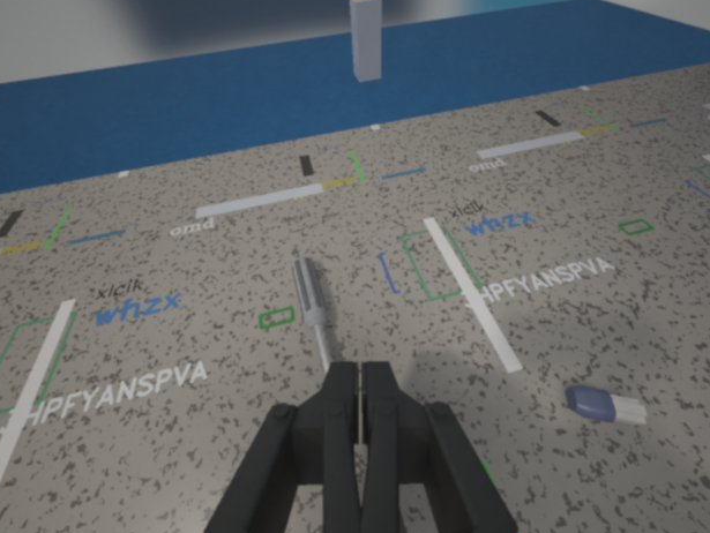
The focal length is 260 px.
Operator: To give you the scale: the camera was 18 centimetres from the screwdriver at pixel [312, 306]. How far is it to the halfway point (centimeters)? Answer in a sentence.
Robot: It works out to 9 centimetres.
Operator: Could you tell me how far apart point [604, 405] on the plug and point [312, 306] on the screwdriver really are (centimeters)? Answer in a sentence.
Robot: From point [604, 405] on the plug to point [312, 306] on the screwdriver it is 18 centimetres.
